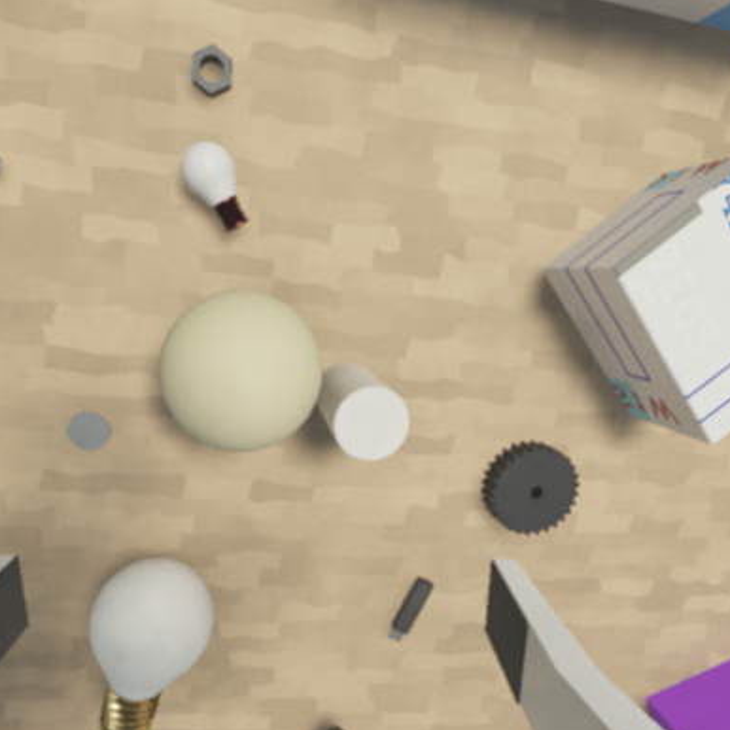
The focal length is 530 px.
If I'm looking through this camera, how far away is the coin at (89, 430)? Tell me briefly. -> I'd estimate 0.234 m.
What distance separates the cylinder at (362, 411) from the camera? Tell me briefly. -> I'd estimate 0.204 m.
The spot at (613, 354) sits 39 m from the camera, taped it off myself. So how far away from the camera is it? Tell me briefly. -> That 39 m doesn't fit this picture. I'd estimate 0.271 m.
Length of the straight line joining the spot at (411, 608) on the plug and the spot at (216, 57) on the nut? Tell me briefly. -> Around 0.28 m, point to point.
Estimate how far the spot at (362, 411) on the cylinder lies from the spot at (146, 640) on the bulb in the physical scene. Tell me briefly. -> ~0.131 m
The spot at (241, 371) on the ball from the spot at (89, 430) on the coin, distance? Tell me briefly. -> Close to 0.104 m.
